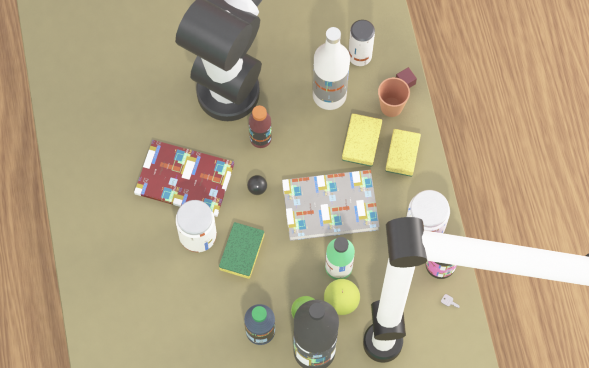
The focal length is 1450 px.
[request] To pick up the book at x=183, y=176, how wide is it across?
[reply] around 0.13 meters
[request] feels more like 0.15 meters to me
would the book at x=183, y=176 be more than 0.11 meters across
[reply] yes
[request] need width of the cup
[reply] around 0.07 meters
